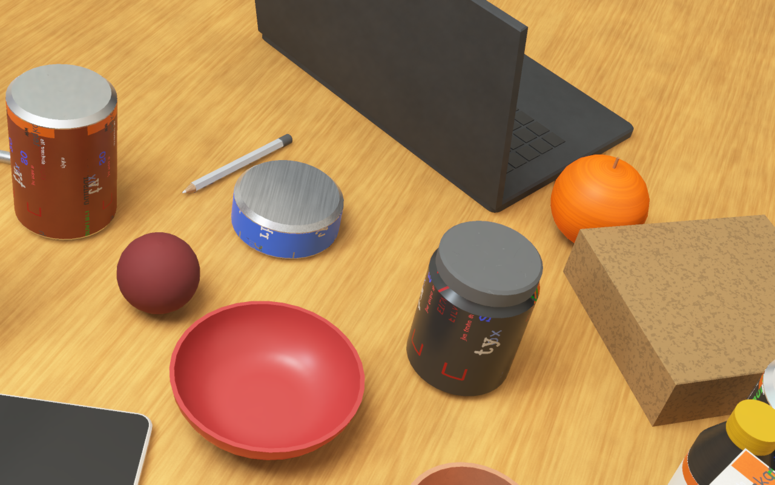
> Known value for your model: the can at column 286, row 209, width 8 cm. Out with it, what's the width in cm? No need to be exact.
The width of the can at column 286, row 209 is 8 cm.
